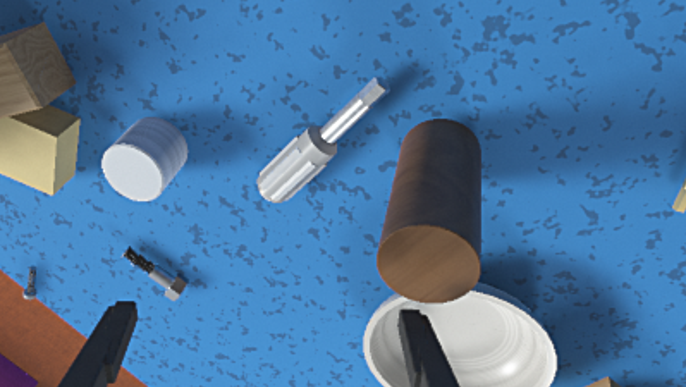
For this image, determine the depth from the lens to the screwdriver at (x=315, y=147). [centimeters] 23.8
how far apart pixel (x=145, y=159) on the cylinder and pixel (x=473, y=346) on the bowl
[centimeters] 18.2
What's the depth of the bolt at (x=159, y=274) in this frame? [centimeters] 30.9
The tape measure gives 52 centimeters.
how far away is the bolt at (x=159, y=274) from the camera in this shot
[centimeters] 52
